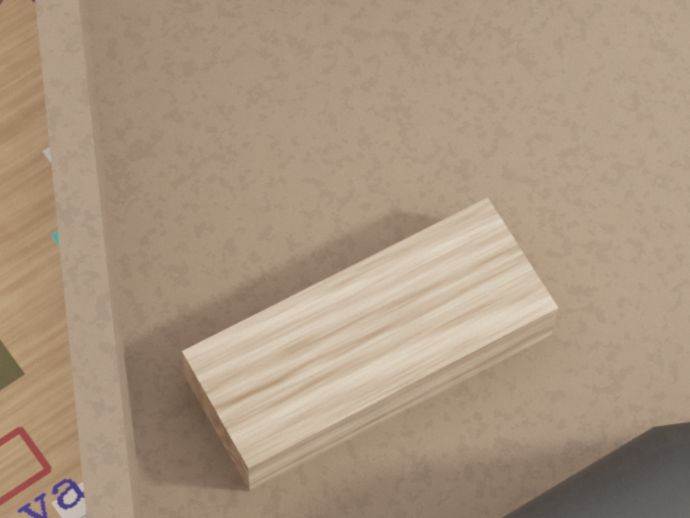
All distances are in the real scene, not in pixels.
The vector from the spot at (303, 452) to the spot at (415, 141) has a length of 11 centimetres.
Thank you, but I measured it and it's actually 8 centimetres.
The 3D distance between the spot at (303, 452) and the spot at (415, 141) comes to 8 centimetres.
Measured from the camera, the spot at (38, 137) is 54 centimetres away.
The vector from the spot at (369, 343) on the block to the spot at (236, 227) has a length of 5 centimetres.
